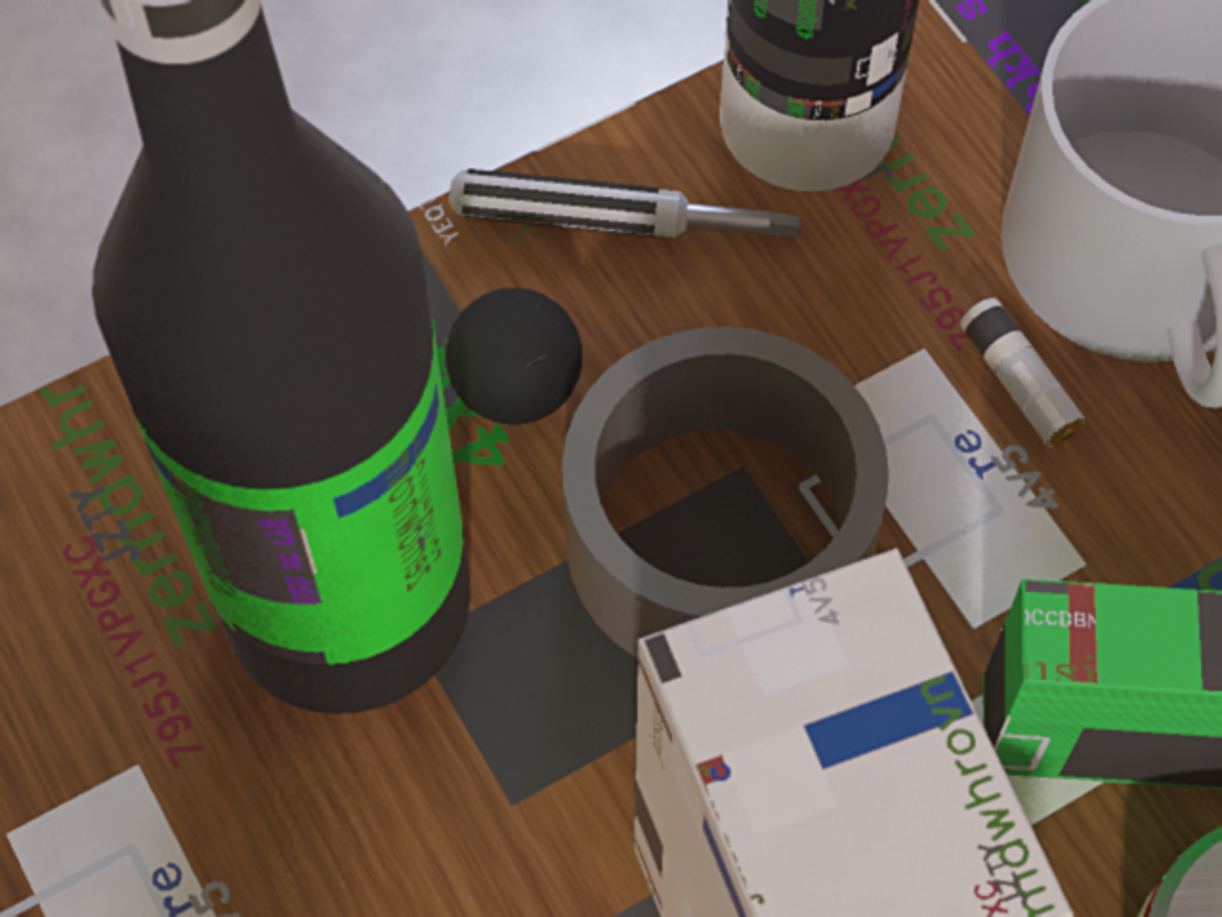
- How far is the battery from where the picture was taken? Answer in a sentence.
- The distance from the camera to the battery is 0.695 metres.
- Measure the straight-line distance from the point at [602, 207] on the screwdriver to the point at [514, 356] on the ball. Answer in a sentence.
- The distance from the point at [602, 207] on the screwdriver to the point at [514, 356] on the ball is 0.079 metres.
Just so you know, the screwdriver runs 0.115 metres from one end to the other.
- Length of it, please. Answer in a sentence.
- The true length of the screwdriver, not its pixel size, is 0.115 metres.
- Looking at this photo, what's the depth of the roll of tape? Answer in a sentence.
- In camera coordinates, the roll of tape has a depth of 0.685 metres.
